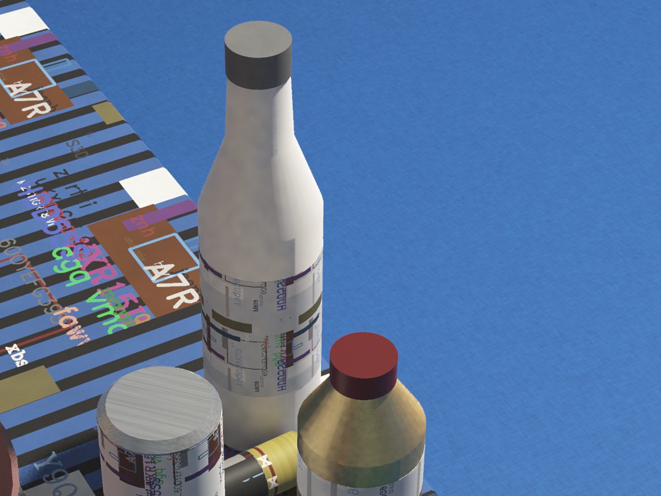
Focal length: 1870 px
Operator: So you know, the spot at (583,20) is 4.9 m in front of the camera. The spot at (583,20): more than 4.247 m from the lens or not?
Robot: yes
